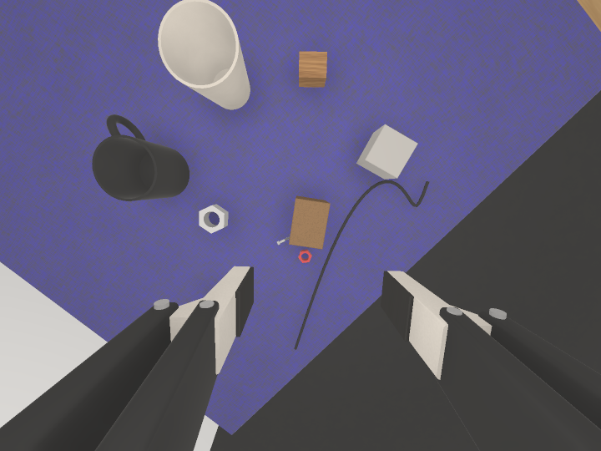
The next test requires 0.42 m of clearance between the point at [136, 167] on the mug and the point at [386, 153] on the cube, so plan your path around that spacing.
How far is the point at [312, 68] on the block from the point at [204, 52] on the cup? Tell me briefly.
Close to 0.138 m.
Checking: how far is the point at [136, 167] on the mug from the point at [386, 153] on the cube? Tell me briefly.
About 0.368 m.
